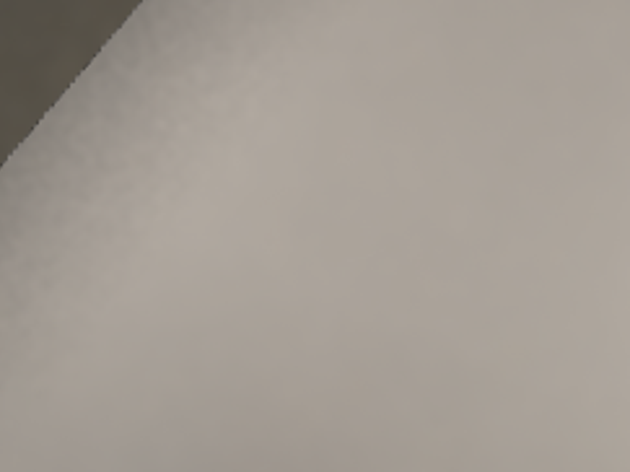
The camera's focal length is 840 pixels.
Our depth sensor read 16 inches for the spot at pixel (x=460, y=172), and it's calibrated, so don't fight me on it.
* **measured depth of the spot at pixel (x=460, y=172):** 16 inches.
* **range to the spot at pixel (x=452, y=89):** 16.4 inches.
